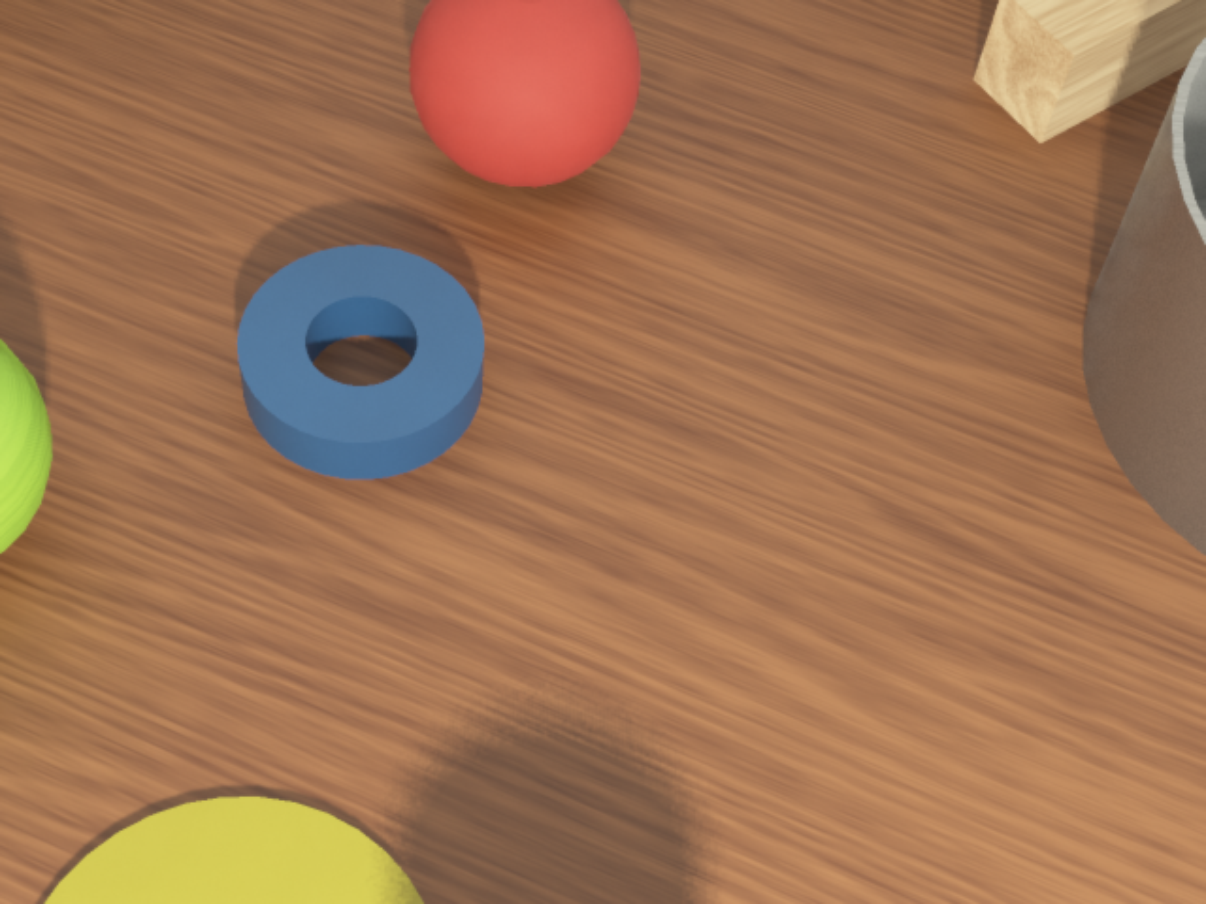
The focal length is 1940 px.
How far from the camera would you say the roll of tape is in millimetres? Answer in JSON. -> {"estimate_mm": 541}
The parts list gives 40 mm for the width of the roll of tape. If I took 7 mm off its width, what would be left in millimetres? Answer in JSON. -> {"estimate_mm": 33}
